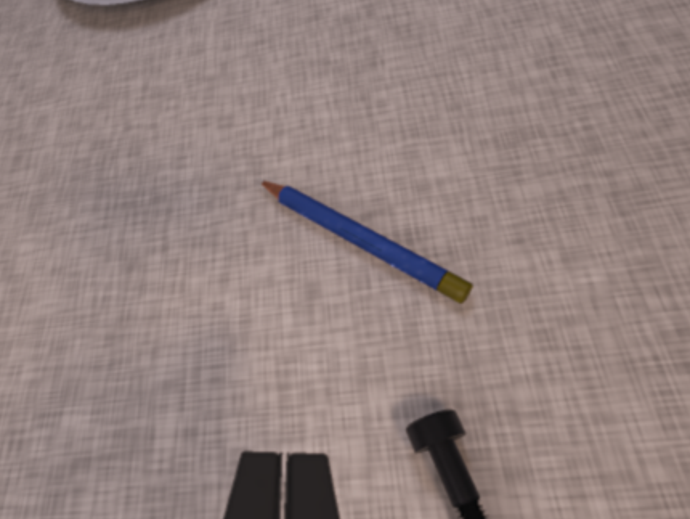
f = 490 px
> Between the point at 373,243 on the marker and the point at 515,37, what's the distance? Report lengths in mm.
My estimate is 176 mm.
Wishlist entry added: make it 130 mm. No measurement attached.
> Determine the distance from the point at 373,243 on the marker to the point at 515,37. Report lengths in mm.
Straight line: 176 mm.
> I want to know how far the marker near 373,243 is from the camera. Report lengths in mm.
Depth: 252 mm.
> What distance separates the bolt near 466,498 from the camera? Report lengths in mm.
189 mm.
